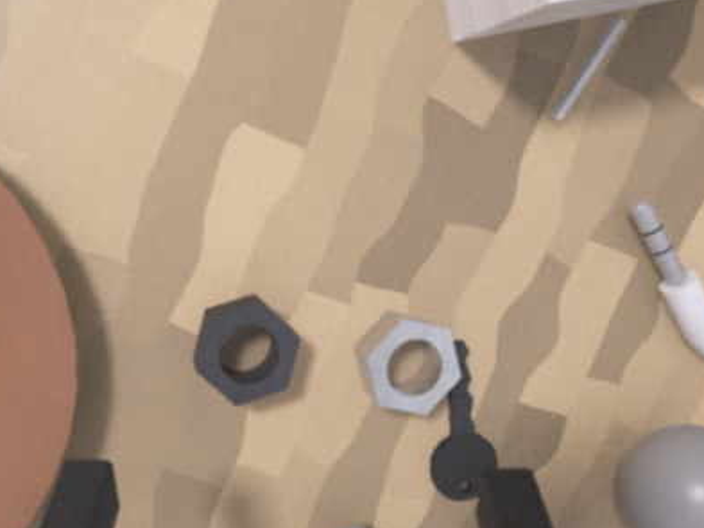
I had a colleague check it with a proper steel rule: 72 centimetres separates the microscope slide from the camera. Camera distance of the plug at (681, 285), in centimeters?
23 centimetres.
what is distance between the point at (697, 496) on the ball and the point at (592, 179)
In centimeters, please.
9.7 centimetres.
